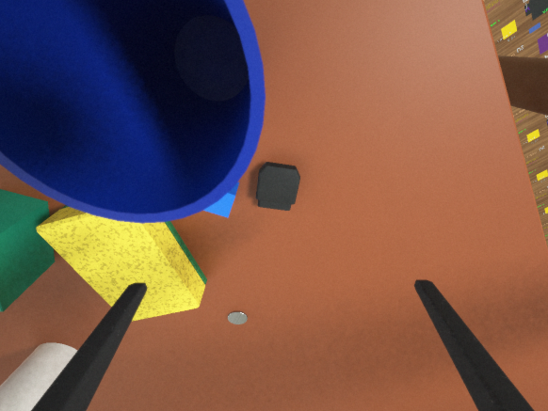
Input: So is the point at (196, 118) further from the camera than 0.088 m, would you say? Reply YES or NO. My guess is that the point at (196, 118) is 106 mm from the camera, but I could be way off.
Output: YES
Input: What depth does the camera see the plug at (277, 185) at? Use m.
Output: 0.175 m
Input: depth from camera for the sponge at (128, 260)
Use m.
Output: 0.185 m
